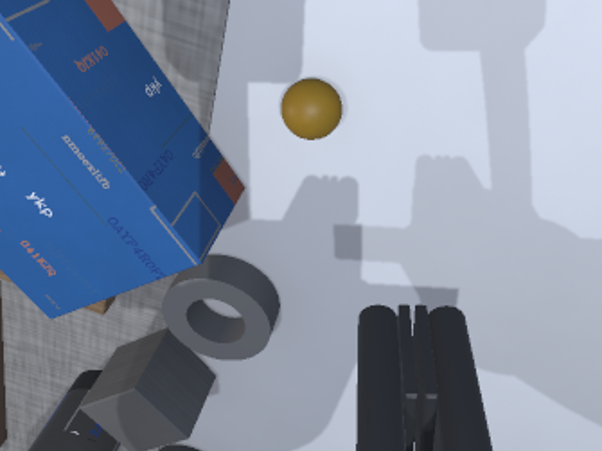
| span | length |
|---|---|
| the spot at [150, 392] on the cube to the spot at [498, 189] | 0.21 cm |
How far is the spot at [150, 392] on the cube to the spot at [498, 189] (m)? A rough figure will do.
About 0.21 m, going by the photo. Is 0.21 cm a typo?

